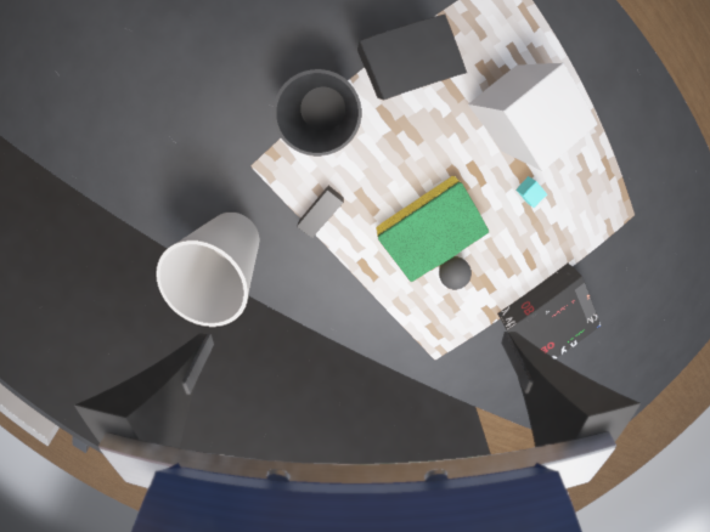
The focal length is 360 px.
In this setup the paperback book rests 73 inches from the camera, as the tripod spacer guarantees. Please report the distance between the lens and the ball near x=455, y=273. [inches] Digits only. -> 15
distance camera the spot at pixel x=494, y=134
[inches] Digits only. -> 13
